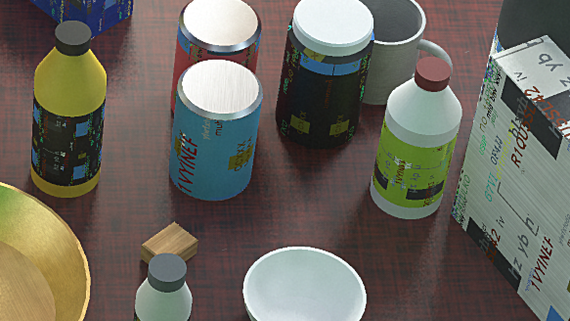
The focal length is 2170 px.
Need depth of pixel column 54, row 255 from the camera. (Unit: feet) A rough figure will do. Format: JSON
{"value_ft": 6}
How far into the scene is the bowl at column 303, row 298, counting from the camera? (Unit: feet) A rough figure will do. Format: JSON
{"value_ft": 6}
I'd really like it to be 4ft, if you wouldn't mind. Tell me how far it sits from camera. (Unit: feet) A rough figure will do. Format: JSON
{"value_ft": 6}
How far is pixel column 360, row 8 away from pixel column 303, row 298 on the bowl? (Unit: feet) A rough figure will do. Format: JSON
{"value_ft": 1}
